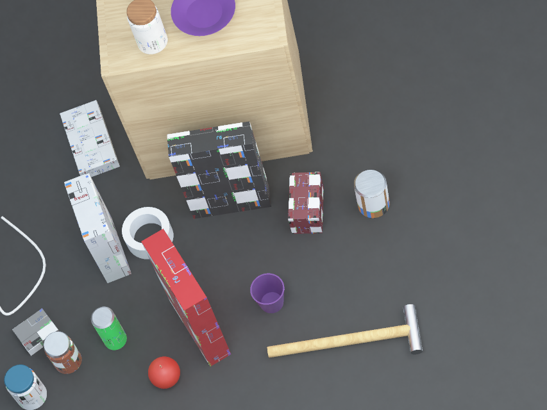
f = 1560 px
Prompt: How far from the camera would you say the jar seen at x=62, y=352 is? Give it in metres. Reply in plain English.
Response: It's about 3.4 m away.

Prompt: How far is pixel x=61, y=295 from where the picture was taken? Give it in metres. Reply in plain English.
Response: Maybe 3.6 m.

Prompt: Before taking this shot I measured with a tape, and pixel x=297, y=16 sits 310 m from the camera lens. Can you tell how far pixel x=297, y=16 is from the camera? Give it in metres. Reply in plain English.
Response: It looks closer to 3.9 m, so I'd double-check that 310 m.

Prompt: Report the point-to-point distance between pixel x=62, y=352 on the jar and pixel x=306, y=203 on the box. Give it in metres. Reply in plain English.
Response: Around 0.6 m.

